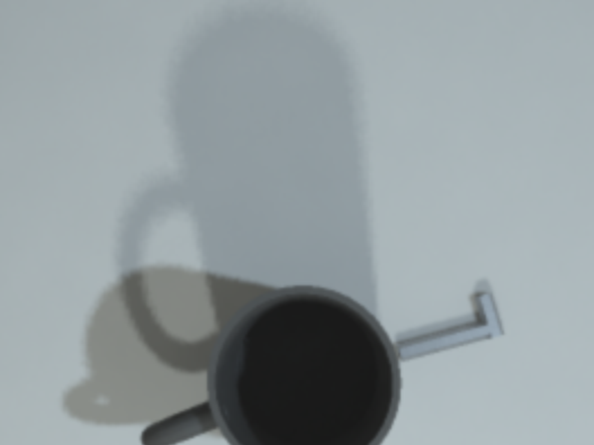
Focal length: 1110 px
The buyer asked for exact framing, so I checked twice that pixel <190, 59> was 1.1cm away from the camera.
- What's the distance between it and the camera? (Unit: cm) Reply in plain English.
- I think there's been a mix-up: it looks like 53.7cm, not 1.1cm.
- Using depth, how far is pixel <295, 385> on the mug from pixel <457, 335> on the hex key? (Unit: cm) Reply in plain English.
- 7.7cm or so.
